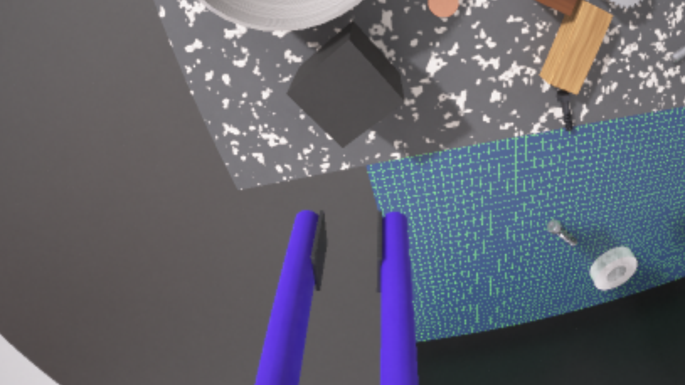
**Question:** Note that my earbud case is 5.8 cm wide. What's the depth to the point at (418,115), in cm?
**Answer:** approx. 32.9 cm

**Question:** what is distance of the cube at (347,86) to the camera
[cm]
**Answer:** approx. 25.6 cm

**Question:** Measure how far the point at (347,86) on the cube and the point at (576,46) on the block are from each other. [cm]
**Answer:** approx. 18.7 cm

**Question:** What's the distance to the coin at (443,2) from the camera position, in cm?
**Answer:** approx. 26.5 cm

